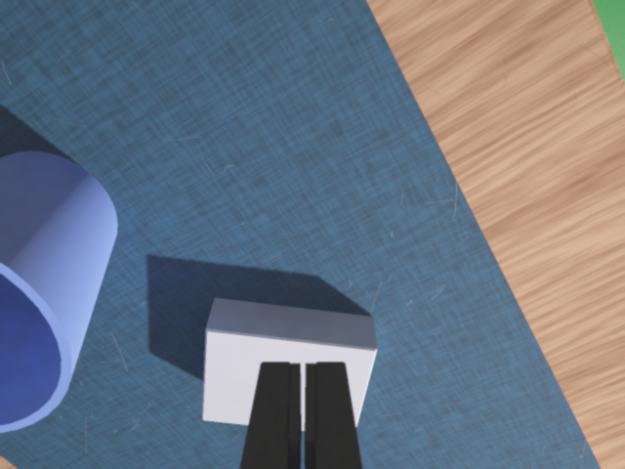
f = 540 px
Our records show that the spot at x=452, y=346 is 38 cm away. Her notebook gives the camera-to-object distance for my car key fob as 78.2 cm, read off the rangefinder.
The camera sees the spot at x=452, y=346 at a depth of 38 cm.
